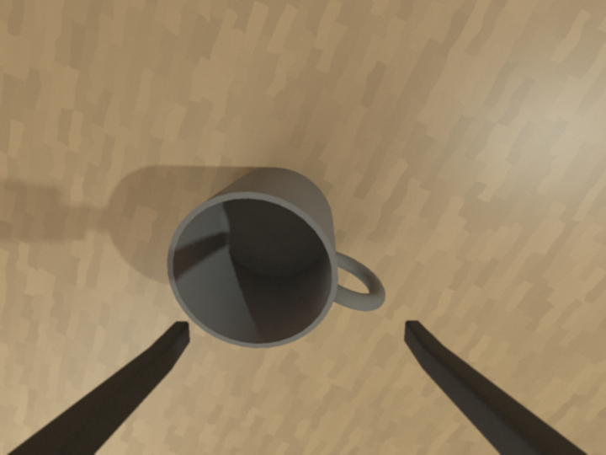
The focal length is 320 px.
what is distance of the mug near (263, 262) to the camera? 246 mm
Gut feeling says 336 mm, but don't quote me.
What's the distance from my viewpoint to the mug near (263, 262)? 246 mm
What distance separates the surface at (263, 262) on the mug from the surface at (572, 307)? 243 mm
